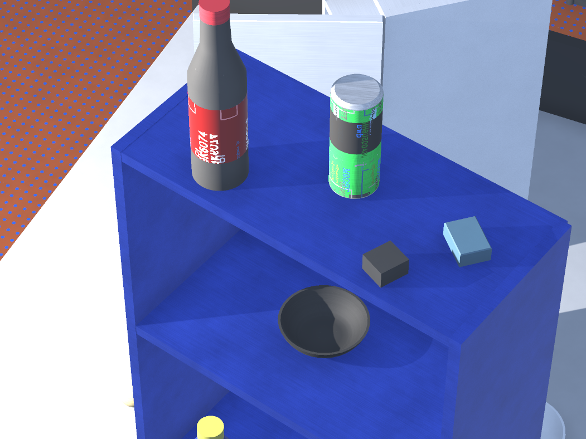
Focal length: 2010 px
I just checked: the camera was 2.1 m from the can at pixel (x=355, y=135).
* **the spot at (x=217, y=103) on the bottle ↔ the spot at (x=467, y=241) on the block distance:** 0.3 m
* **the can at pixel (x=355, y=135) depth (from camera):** 2.1 m
